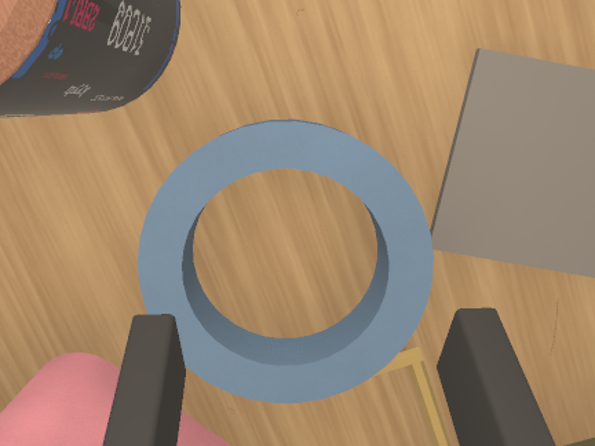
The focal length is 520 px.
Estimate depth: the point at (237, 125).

201 mm

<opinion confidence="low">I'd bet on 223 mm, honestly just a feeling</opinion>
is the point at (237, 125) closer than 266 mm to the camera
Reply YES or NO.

YES

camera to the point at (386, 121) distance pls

202 mm

